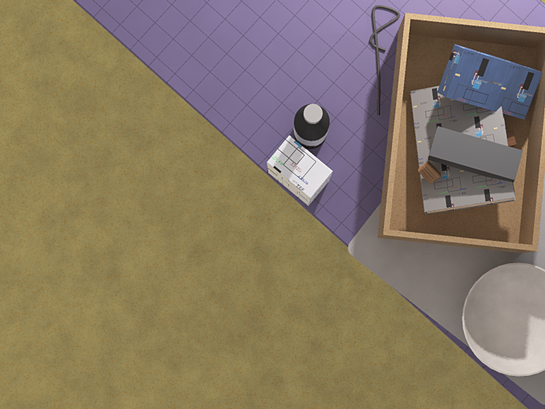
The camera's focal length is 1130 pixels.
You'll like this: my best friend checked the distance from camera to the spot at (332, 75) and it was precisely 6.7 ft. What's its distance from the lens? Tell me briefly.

The camera is 6.7 ft from the spot at (332, 75).

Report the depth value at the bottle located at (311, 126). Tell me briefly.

The depth is 6 ft.

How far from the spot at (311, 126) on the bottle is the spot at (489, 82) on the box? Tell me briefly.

1.1 ft

